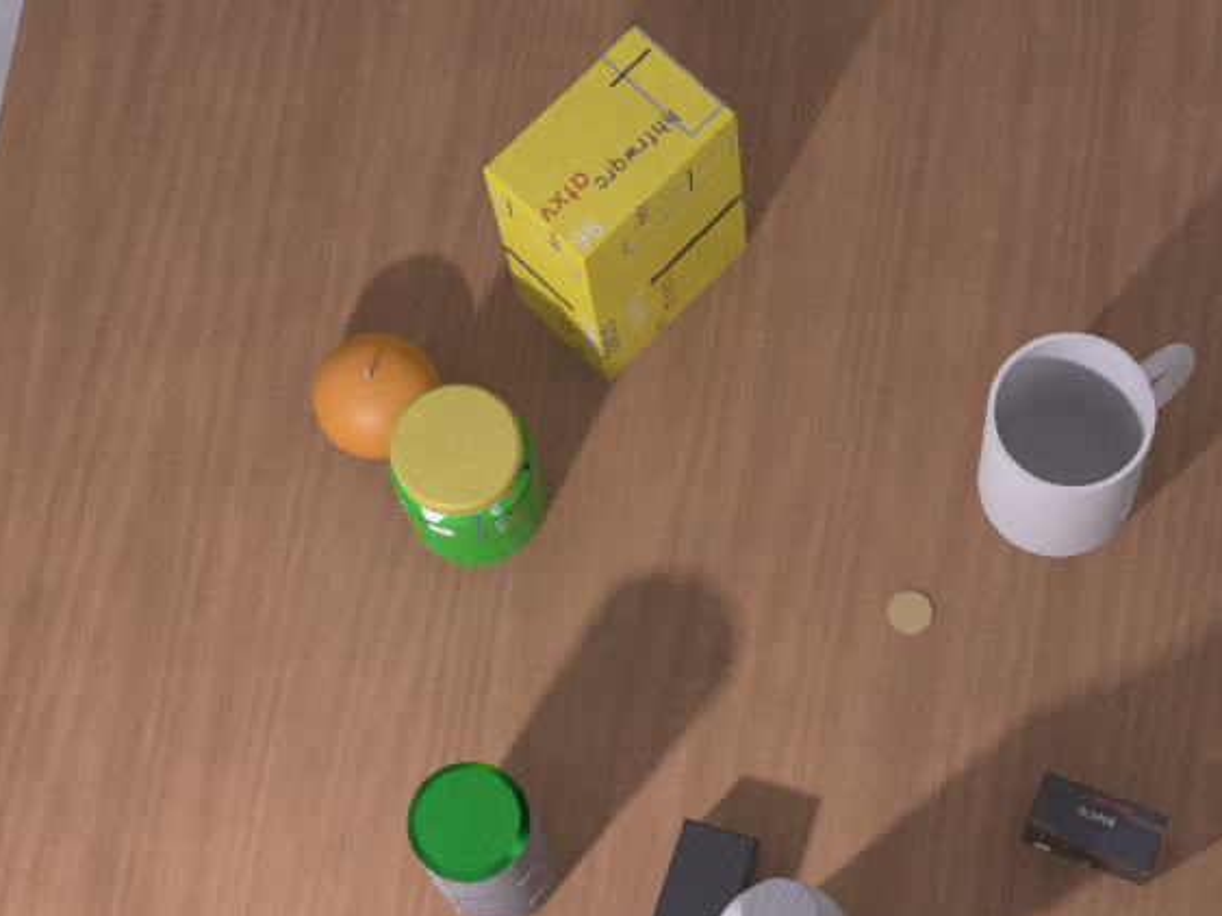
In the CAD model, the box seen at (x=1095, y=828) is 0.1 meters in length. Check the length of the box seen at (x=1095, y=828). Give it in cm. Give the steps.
True size ~ 10.0 cm (from the question)
Answer: 10.0 cm
